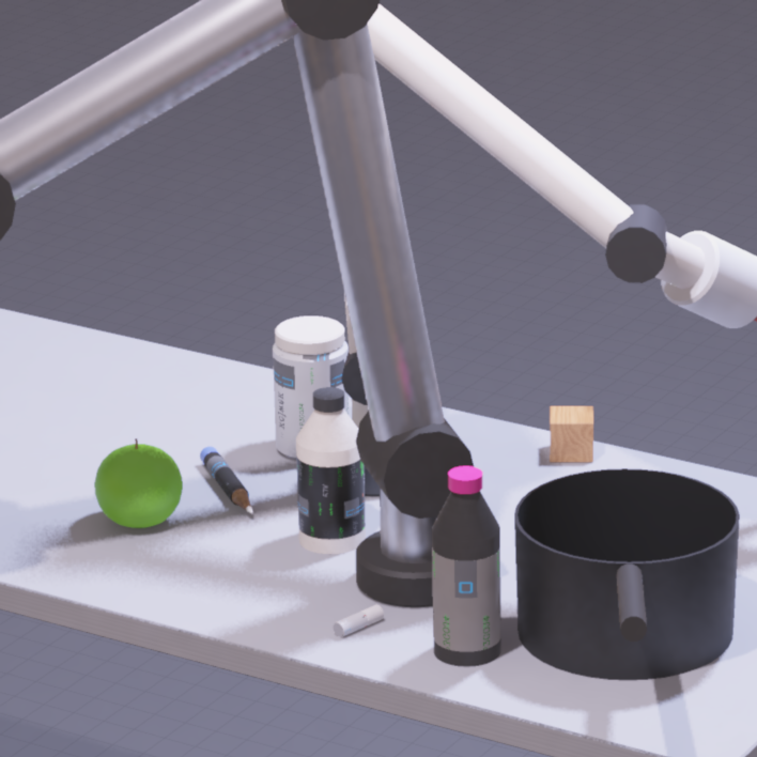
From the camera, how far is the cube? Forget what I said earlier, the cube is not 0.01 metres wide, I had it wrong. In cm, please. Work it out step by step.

True size ≈ 4.2 cm
Edge pixels: (550, 434), (592, 434)
Size in pixels = 592 - 550 = 42 px
Focal length ≈ 3740 px
Depth = focal length * true size / size in pixels = 3740 * 4.2 / 42 = 374.0 cm
